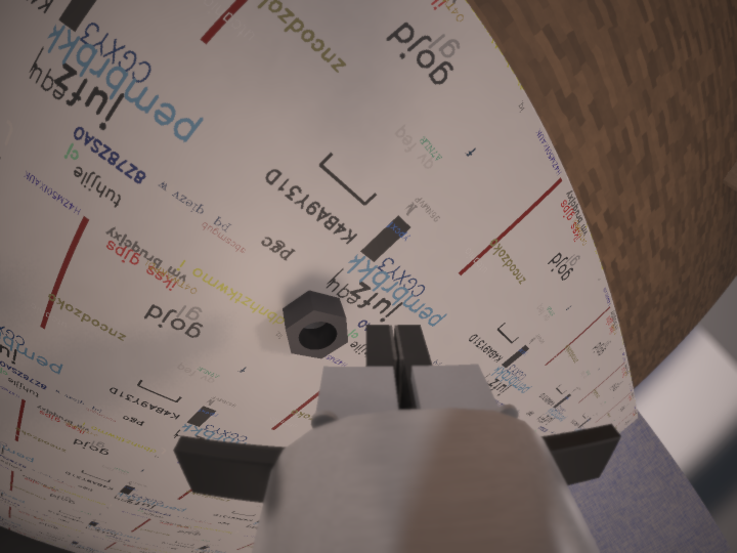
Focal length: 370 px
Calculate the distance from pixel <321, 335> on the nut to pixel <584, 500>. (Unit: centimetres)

90.5

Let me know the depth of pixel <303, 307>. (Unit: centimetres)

18.5

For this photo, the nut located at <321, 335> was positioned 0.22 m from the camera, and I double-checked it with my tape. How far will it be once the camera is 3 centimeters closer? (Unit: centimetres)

19

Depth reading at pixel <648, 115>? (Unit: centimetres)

128.7

